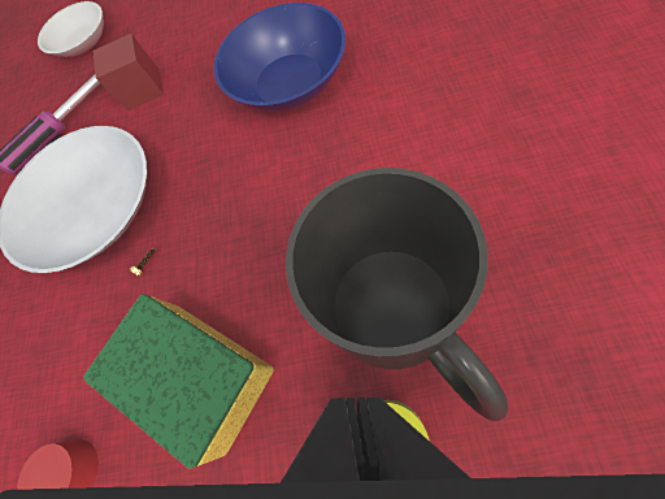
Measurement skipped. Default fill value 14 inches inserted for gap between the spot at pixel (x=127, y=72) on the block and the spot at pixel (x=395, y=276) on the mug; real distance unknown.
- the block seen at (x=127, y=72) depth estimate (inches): 12.4
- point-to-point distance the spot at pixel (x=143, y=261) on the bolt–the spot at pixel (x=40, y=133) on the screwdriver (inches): 7.5
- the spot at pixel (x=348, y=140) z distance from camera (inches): 11.2
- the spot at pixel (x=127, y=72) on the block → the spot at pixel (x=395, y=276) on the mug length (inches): 11.7
